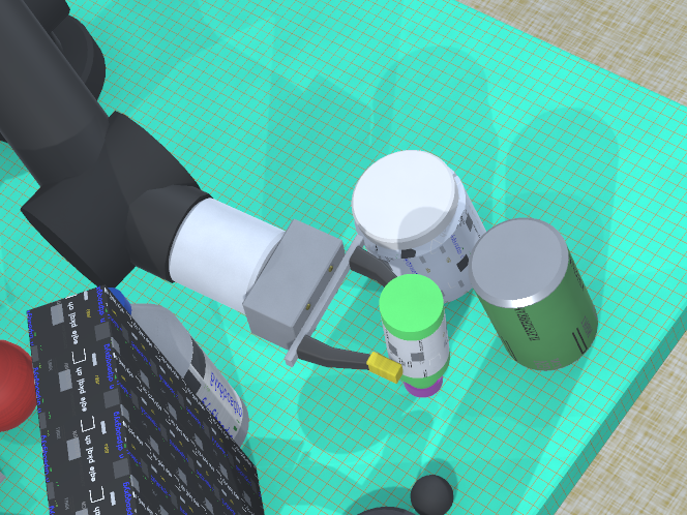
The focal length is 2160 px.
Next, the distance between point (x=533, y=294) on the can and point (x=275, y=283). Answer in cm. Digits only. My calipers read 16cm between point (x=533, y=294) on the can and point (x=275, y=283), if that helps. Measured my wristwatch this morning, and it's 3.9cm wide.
16
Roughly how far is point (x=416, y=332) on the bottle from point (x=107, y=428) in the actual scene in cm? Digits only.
21
